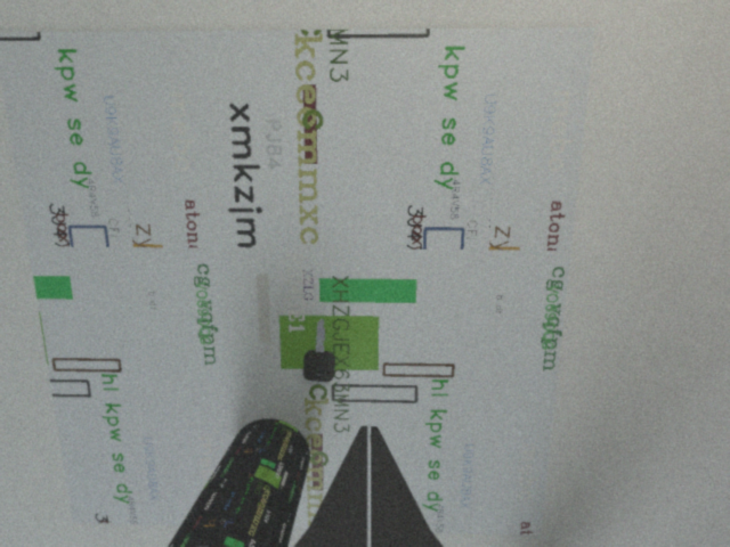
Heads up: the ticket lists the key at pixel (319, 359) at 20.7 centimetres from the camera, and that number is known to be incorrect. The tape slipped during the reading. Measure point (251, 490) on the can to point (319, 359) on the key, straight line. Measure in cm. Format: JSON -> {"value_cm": 9.7}
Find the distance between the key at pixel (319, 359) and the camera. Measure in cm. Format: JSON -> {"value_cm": 28.2}
